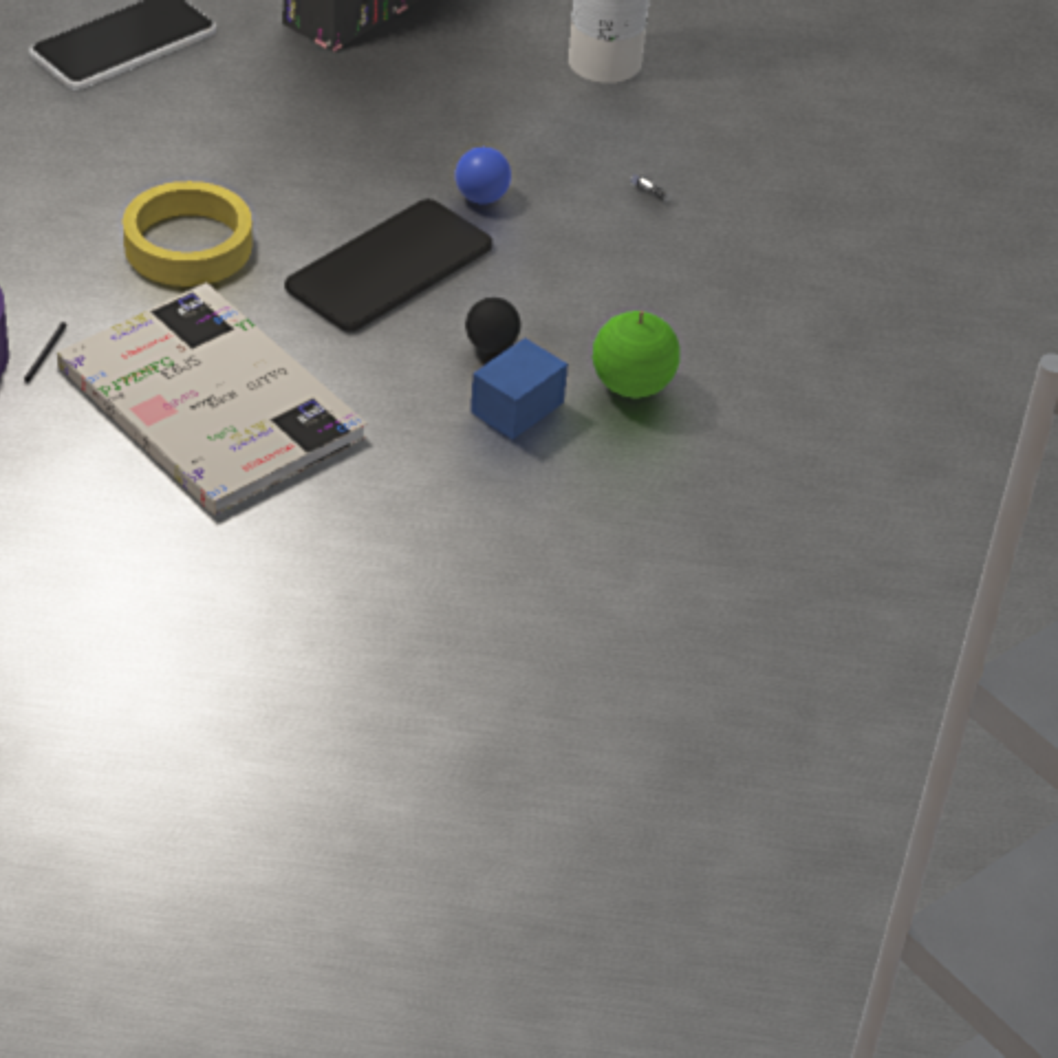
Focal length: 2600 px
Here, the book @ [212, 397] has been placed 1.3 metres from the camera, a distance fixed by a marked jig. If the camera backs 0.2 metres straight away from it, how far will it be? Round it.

1.5 metres

